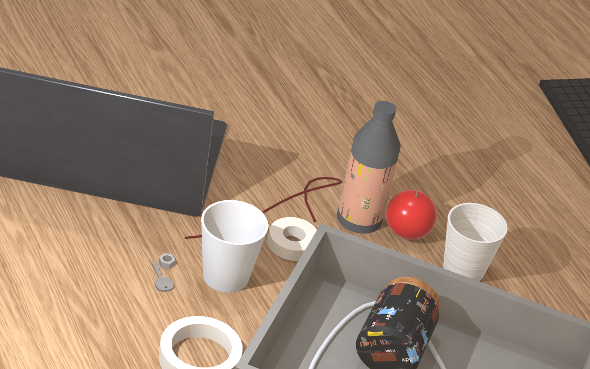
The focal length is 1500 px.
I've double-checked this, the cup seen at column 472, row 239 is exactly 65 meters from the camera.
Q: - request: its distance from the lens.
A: About 2.1 meters, going by the photo. Is 65 meters a typo?
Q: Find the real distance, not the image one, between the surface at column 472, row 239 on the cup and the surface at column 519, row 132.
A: Around 0.33 meters, point to point.
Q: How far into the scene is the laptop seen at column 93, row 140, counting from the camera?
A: Roughly 2.02 meters from the viewpoint.
